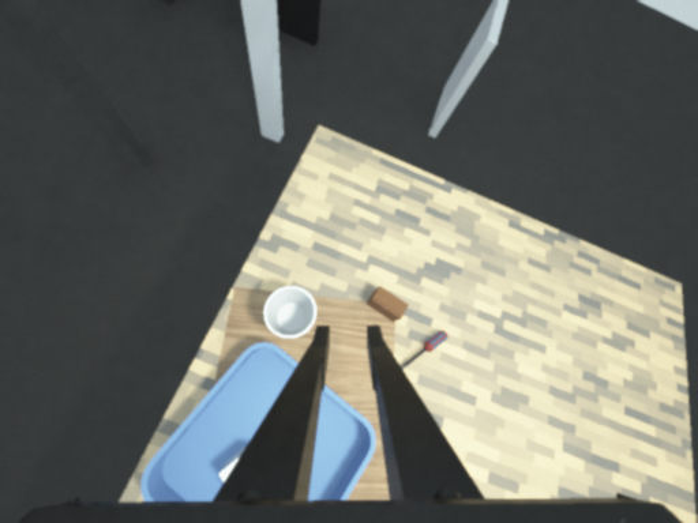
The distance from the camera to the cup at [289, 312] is 0.5 m.
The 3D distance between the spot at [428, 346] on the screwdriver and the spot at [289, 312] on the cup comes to 0.25 m.
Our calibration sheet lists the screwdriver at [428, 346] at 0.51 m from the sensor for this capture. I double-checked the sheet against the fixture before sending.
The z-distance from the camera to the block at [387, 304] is 0.49 m.
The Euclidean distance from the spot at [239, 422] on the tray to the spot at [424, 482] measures 0.47 m.
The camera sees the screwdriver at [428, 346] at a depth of 0.51 m.
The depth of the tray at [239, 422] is 0.44 m.
